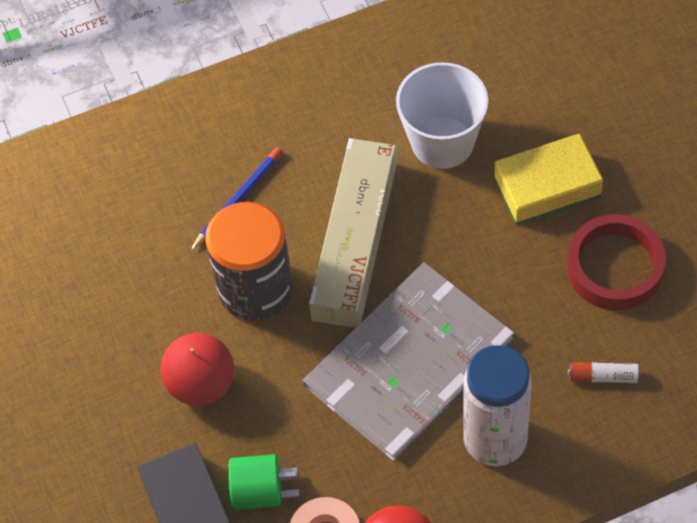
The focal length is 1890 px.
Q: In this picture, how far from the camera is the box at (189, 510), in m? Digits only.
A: 1.72
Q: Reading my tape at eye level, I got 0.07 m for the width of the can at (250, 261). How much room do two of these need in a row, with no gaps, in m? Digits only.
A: 0.14
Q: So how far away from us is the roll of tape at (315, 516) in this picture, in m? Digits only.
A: 1.68
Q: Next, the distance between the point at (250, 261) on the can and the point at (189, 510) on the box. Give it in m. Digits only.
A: 0.23
